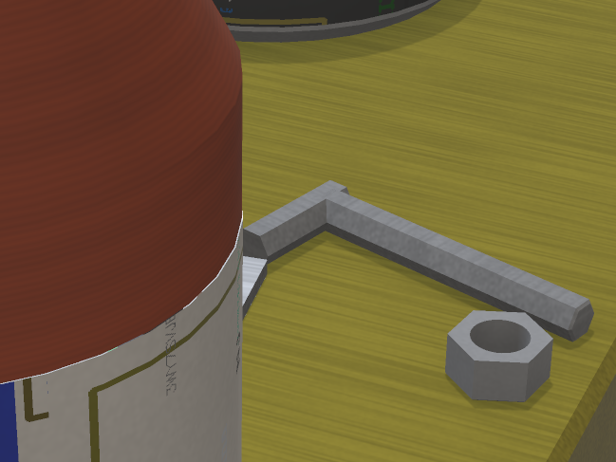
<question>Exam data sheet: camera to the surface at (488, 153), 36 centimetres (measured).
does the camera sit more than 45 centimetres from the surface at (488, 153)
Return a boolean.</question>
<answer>false</answer>
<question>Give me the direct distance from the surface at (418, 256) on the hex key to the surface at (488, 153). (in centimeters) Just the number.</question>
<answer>4</answer>
